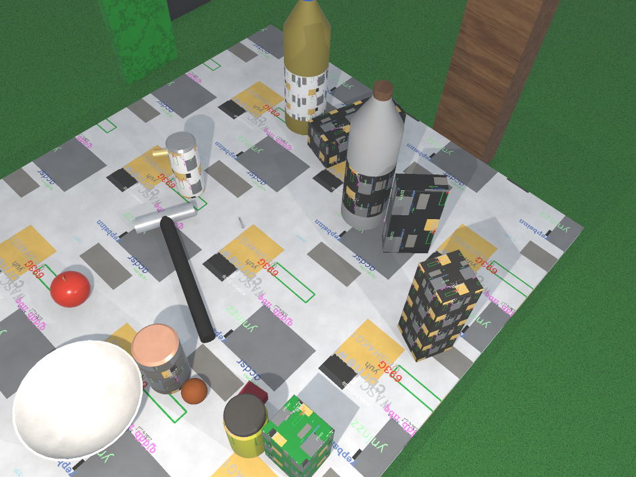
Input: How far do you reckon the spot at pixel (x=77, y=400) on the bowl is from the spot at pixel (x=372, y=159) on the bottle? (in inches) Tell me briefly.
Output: 23.3 inches
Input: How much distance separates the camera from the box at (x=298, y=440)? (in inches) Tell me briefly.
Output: 29 inches.
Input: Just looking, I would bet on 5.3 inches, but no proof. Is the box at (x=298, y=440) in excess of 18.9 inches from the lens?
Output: yes
